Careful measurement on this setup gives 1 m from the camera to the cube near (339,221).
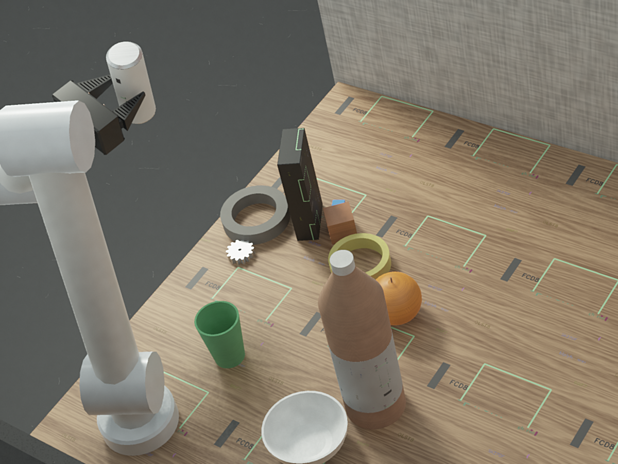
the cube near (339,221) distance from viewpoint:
1 m
